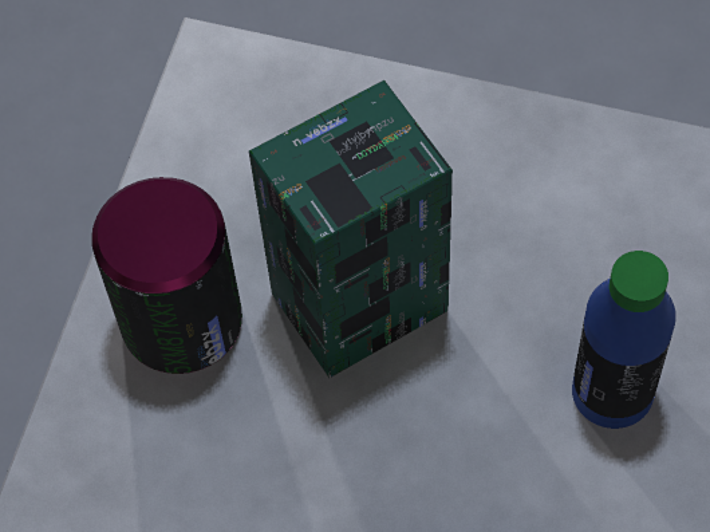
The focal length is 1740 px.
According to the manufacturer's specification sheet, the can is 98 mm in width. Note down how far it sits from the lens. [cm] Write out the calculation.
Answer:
True size = 9.8 cm (as stated)
Endpoints: (109, 295), (231, 254)
Size in the image = √((231 - 109)² + (295 - 254)²) = 129 px
Distance = focal length × true size / size in the image = 1740 × 9.8 / 129 = 132.2 cm
